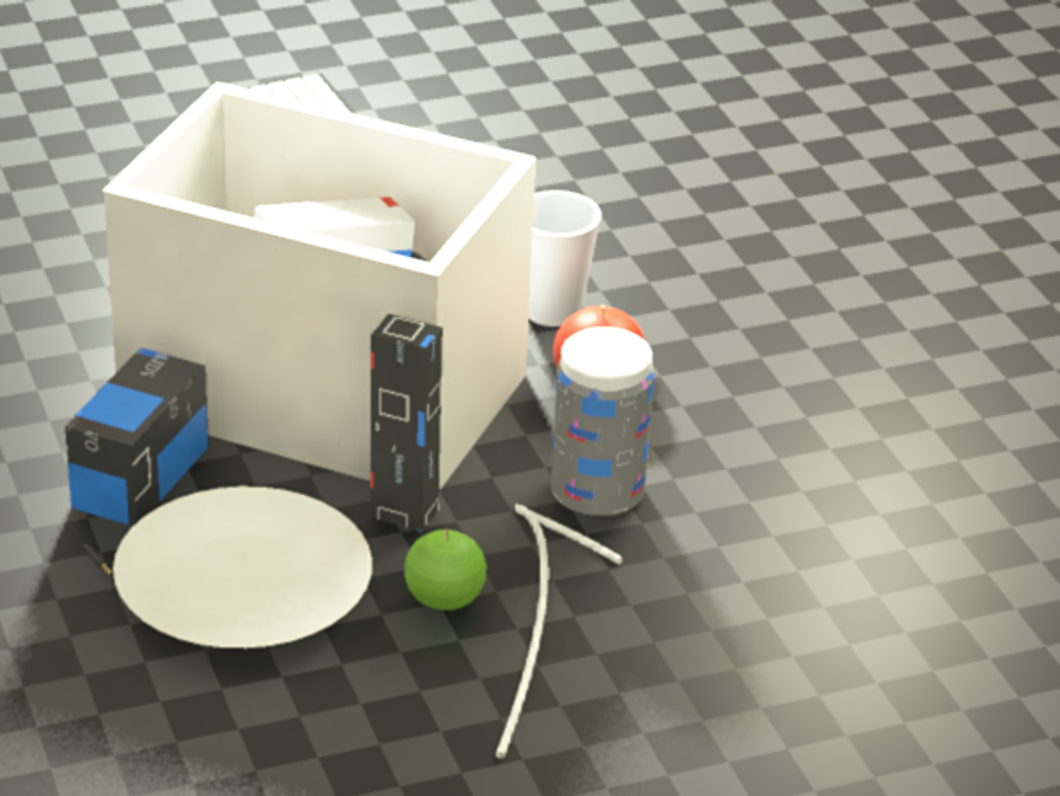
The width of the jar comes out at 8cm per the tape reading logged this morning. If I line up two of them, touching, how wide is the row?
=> That comes to 16cm.
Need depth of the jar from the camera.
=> The depth is 240cm.
